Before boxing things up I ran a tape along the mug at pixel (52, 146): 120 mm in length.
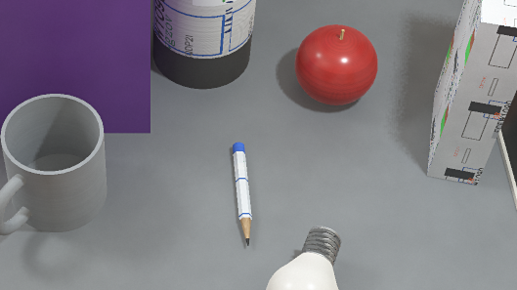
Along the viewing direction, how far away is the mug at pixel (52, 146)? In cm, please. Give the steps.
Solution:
Real size ≈ 12.0 cm, as given
Endpoints: (47, 94), (47, 230)
Size in pixels = 230 - 94 = 136 px
Focal length ≈ 1030 px
Distance from the camera = focal length × real size / size in pixels = 1030 × 12.0 / 136 = 90.9 cm
